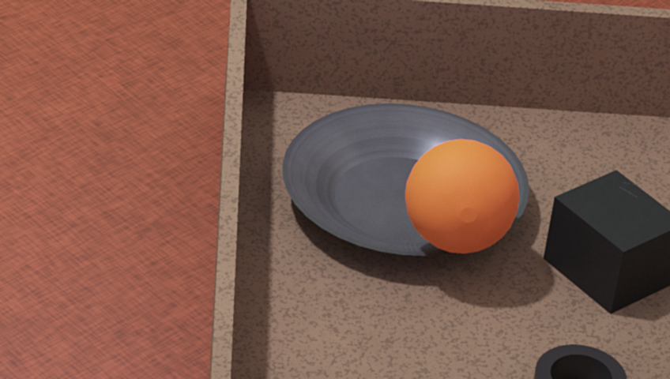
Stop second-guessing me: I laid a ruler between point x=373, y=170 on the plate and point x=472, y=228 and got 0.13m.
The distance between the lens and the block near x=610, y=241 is 1.28m.
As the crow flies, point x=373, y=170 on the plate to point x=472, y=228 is 0.13m.
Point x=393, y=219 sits 1.35m from the camera.
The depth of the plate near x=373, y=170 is 1.38m.
